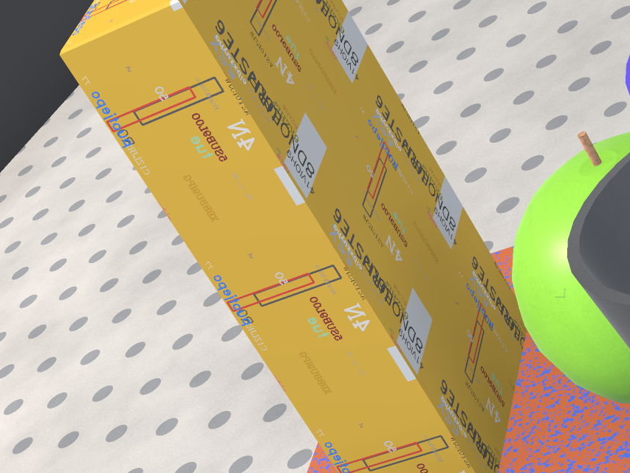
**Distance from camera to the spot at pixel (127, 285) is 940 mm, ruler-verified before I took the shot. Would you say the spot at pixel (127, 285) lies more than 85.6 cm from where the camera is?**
yes

